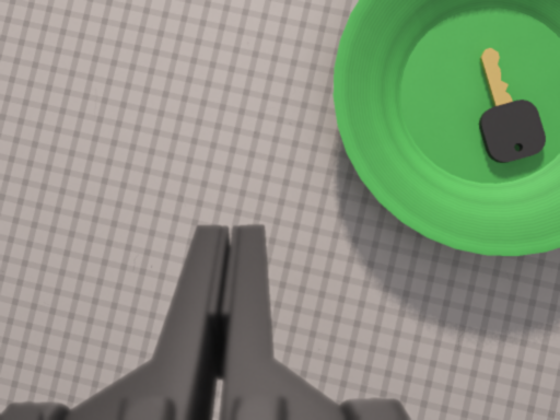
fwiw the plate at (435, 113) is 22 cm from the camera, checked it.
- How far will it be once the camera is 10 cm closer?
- 12 cm
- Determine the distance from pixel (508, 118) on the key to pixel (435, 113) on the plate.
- 3.5 cm
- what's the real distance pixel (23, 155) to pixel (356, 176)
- 17.6 cm
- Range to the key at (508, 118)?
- 21.5 cm
